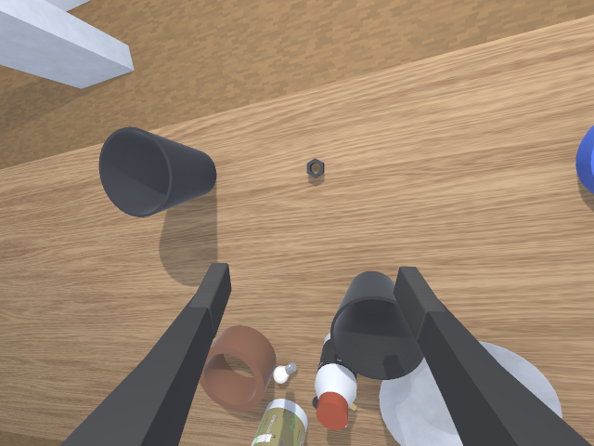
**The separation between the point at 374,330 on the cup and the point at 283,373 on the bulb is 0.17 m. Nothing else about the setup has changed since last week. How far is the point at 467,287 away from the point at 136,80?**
approx. 1.992 m

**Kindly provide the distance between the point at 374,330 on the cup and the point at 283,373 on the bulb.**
0.17 m

